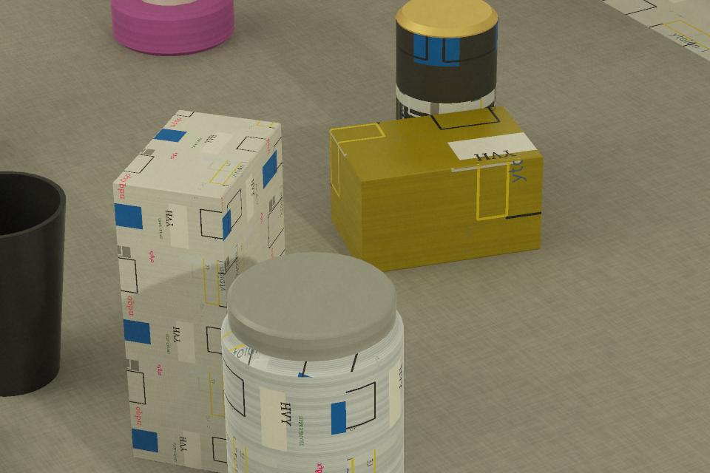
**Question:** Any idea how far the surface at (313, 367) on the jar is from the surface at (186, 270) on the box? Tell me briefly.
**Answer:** Around 130 millimeters.

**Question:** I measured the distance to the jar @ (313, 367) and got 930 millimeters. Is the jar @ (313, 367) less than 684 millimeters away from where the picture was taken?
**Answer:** No

